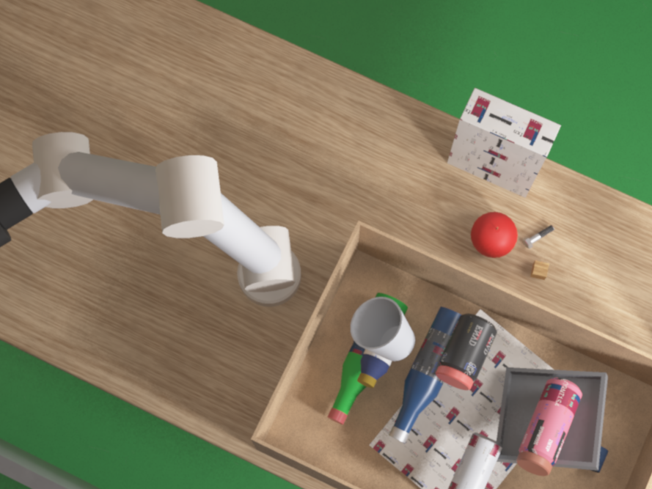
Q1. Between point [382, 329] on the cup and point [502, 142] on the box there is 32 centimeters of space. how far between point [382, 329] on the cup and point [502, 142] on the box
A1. 32 centimeters

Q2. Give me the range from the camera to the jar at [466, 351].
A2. 181 centimeters

